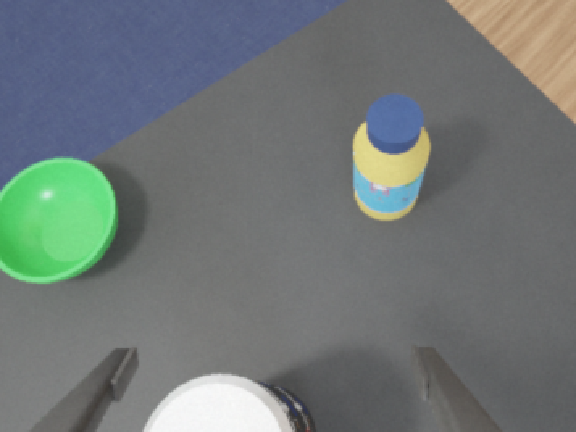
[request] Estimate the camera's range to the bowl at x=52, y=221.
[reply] About 15.4 in.
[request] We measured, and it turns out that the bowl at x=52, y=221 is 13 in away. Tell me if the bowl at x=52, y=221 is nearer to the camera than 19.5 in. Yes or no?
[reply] Yes.
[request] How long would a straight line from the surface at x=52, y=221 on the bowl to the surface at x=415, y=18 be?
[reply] About 10.6 in.
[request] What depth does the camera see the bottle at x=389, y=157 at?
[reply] About 9.5 in.
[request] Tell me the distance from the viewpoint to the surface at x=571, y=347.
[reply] About 10.7 in.
